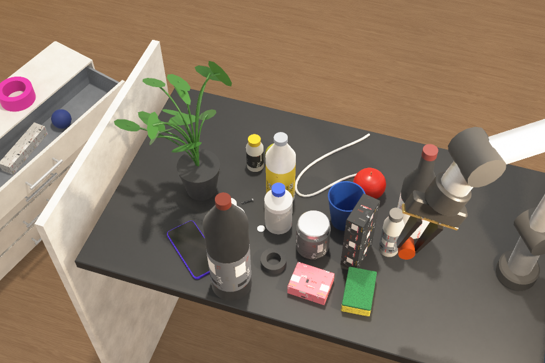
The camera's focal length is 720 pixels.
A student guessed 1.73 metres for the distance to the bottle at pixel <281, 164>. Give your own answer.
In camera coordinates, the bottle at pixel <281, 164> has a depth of 1.57 metres.
